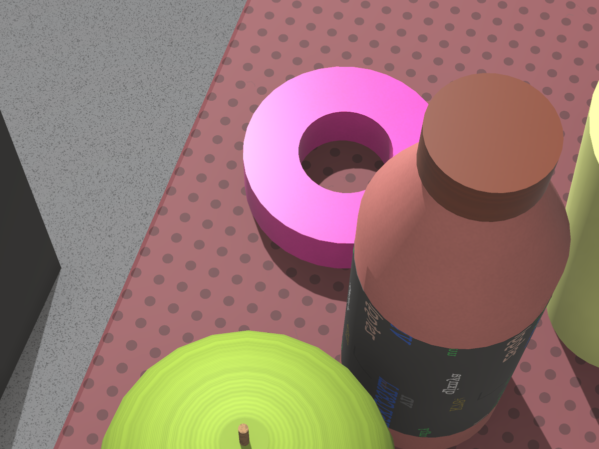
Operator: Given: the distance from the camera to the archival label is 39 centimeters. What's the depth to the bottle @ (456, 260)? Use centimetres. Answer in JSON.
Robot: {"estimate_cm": 26.8}
